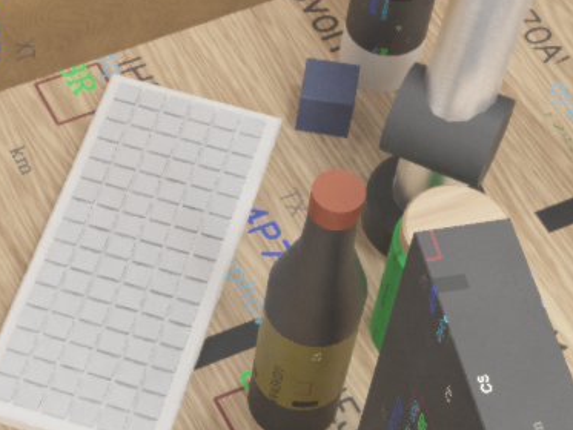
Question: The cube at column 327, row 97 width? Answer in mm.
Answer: 37 mm.

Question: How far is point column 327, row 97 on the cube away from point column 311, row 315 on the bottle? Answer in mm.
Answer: 280 mm.

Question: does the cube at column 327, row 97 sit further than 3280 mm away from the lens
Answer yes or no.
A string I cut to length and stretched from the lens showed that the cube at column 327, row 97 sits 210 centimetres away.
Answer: No.

